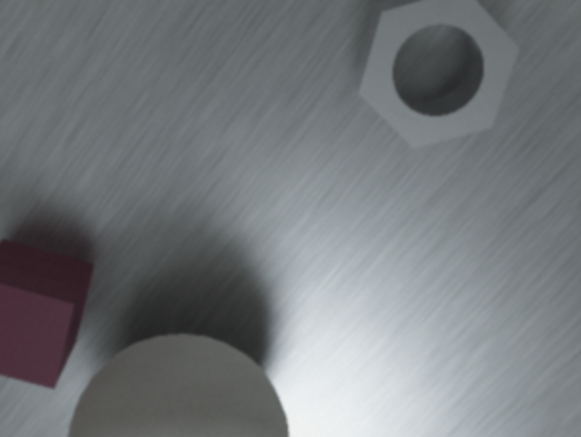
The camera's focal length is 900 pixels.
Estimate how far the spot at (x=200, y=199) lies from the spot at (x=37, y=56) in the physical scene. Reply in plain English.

Around 5.3 cm, point to point.

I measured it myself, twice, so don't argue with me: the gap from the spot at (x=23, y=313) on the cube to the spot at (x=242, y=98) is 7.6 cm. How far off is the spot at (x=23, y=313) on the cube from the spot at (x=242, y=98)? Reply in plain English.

I get 7.6 cm.

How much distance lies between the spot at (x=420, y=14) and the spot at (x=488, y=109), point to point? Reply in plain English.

2.7 cm

